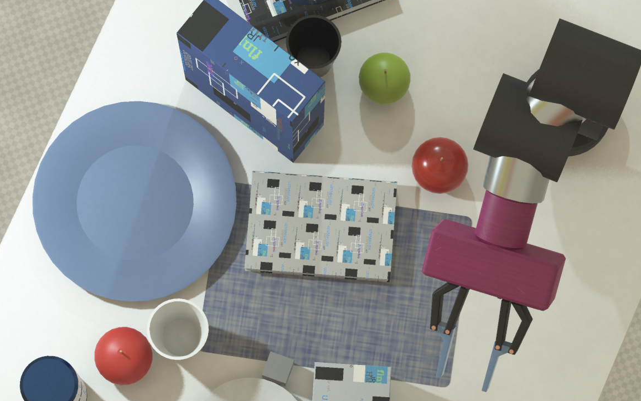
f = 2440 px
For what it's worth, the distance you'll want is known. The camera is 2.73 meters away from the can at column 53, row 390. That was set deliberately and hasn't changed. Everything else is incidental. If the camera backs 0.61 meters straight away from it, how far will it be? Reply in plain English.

That would be 3.34 meters.

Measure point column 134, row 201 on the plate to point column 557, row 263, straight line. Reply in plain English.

The direct distance between point column 134, row 201 on the plate and point column 557, row 263 works out to 0.62 meters.

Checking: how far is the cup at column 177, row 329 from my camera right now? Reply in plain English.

The cup at column 177, row 329 has a depth from the camera of 2.86 meters.

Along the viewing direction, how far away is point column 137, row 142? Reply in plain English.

The camera depth at point column 137, row 142 is 2.9 meters.

